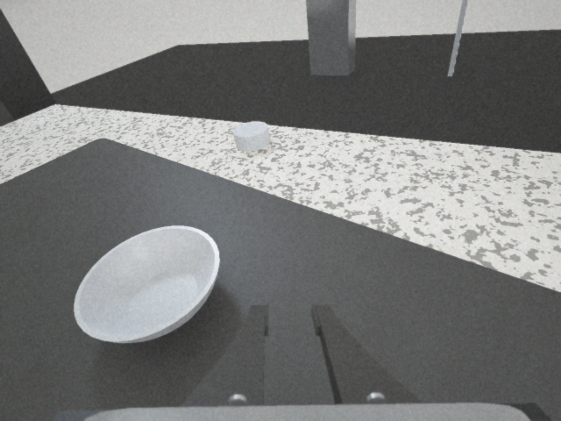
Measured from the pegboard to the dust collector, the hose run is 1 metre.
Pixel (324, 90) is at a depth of 2.73 metres.
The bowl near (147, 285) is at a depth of 0.23 metres.
